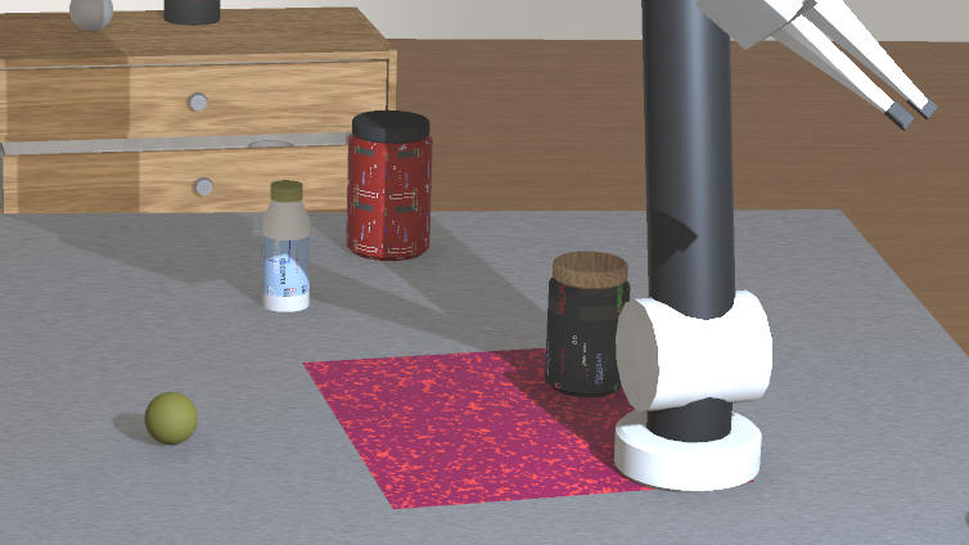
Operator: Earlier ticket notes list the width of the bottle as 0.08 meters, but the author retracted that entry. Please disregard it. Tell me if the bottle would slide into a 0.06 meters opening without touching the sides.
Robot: Yes
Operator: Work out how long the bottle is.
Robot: 0.12 meters
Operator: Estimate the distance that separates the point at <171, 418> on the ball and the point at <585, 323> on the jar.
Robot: 0.37 meters
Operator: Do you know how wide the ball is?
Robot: 0.04 meters
